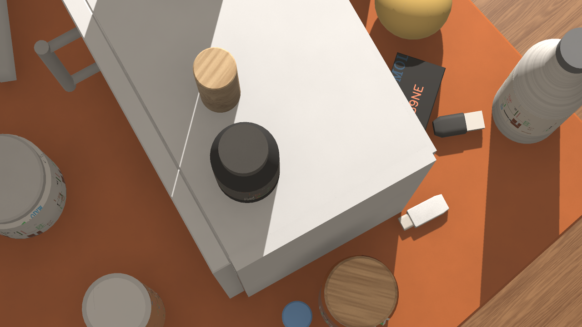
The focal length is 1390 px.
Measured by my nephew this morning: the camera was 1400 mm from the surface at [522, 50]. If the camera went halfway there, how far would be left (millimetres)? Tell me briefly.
Going by the figure you gave, it's 700 mm.
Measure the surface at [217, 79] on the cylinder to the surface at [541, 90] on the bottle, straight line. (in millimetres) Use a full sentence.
From the surface at [217, 79] on the cylinder to the surface at [541, 90] on the bottle it is 228 mm.
